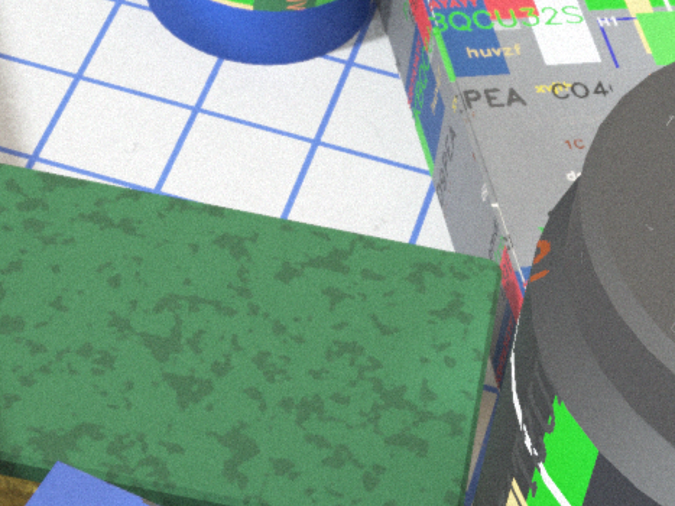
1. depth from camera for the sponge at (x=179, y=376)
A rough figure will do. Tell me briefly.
Close to 38 cm.
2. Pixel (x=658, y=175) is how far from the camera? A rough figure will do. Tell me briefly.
About 30 cm.
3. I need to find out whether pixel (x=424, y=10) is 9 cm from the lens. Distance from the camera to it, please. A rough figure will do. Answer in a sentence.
It's about 46 cm away.
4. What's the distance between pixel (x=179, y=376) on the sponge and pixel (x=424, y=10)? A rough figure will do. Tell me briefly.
Estimated: 11 cm.
